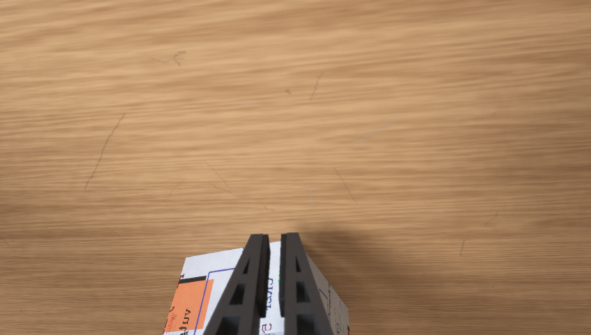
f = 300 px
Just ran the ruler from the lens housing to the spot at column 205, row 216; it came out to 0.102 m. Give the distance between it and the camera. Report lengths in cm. It's 10.2 centimeters, as stated.
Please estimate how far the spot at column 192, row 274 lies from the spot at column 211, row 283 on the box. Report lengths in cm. I get 1.1 centimeters.
